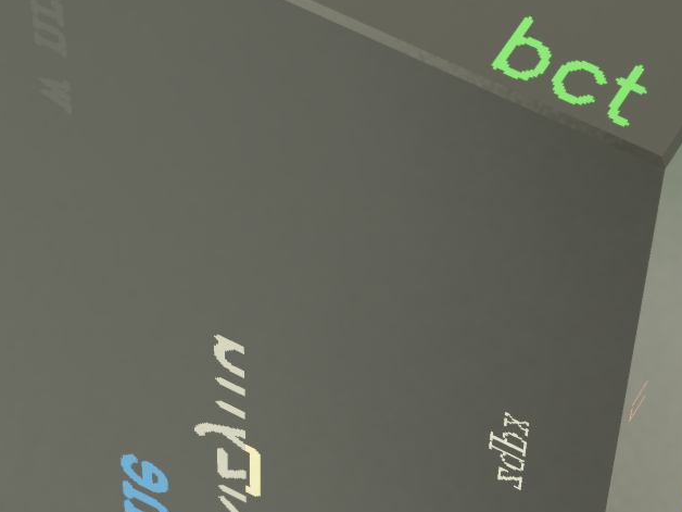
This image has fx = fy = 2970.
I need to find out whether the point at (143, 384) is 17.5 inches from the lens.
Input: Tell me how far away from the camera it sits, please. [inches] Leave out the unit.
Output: 15.5
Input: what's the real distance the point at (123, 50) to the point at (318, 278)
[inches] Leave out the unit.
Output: 1.5
